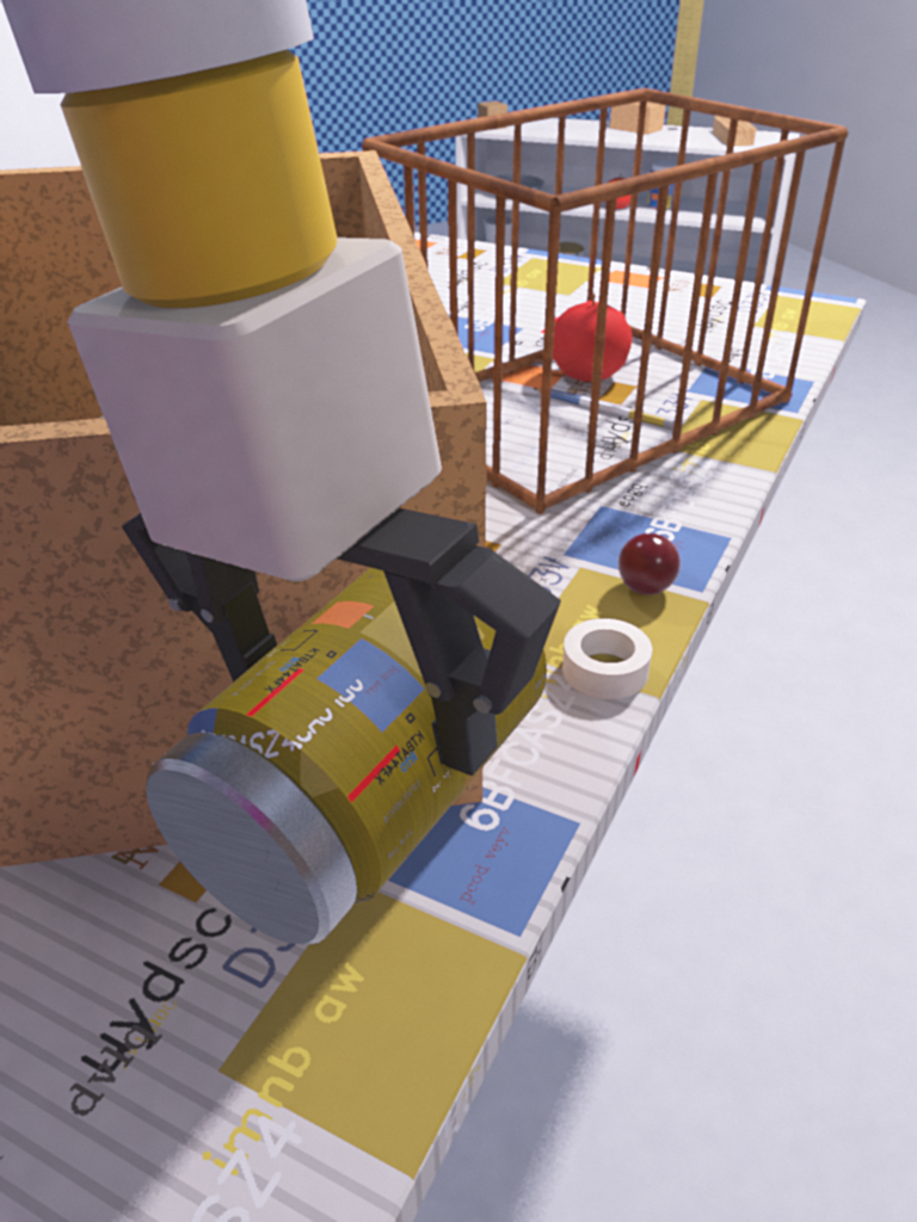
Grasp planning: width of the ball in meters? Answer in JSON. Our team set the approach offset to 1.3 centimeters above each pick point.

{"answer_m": 0.038}

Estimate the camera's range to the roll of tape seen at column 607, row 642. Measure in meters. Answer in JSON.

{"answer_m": 0.59}

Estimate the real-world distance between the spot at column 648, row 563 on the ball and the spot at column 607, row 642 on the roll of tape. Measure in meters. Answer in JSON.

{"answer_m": 0.062}

